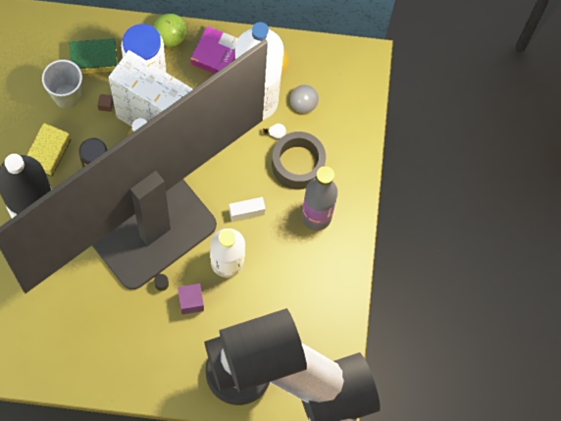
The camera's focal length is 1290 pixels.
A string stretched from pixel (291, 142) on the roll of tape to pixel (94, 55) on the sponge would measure 0.43 meters.
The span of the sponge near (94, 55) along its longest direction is 0.09 meters.
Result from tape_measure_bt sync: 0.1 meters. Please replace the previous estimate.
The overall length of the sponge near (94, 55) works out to 0.1 meters.
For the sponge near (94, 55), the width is 0.07 meters.
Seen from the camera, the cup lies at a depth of 2.81 meters.
